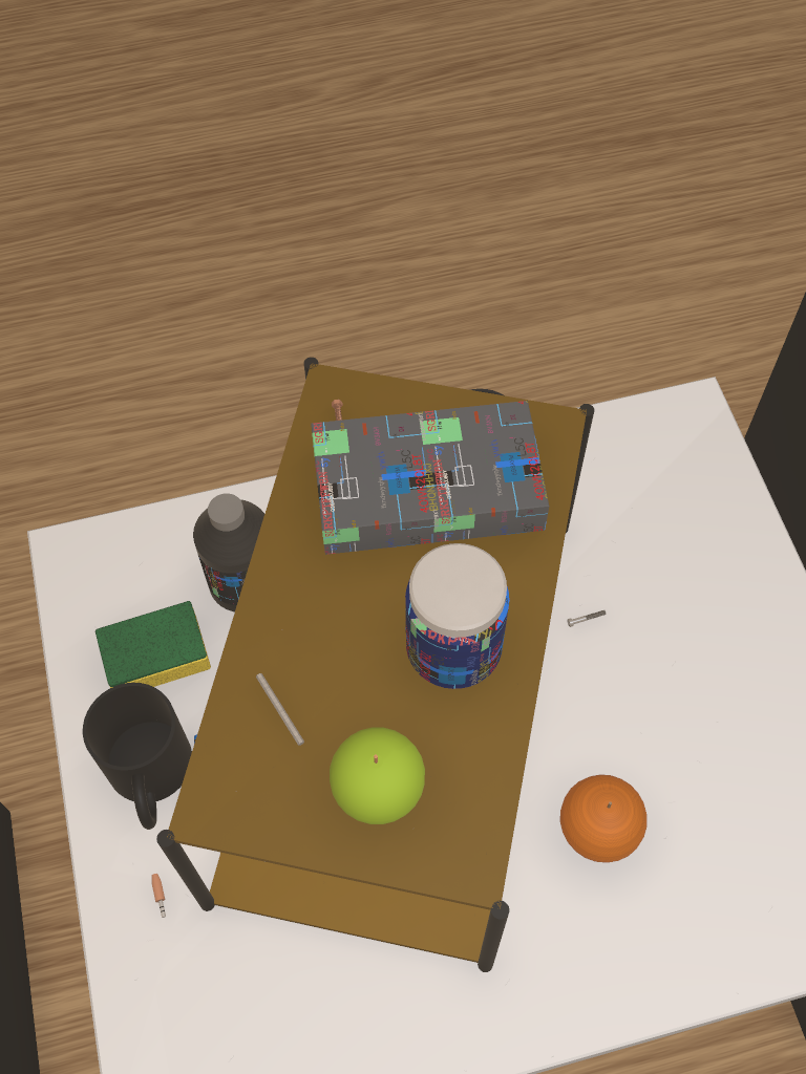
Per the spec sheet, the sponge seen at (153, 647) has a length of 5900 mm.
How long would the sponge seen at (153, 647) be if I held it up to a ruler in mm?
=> I think there's been a mix-up: it looks like 89 mm, not 5900 mm.
